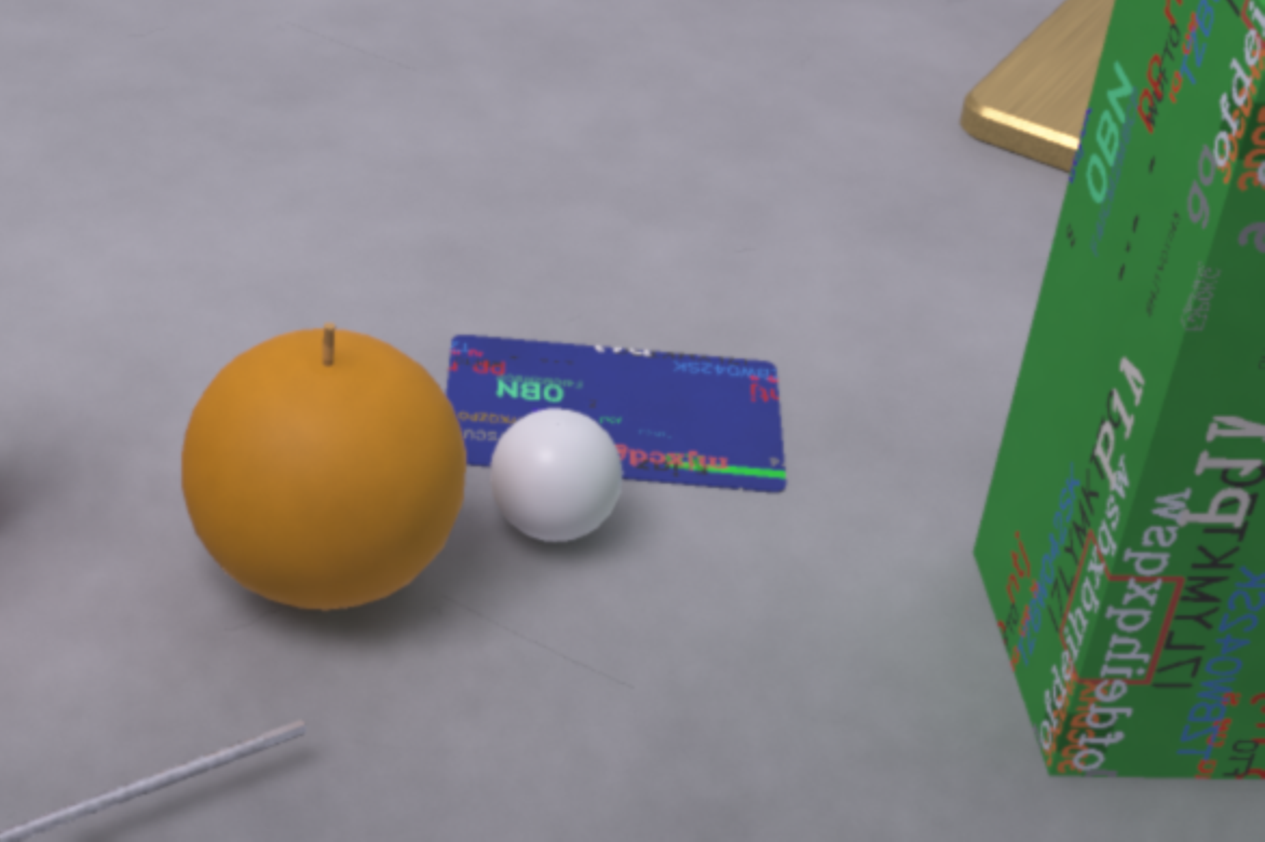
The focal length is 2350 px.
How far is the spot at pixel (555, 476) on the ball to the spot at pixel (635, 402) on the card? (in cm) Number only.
7
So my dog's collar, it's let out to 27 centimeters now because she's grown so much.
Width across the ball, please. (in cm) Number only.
3
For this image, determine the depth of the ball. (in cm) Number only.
54.1
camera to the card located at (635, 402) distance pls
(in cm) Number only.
60.5
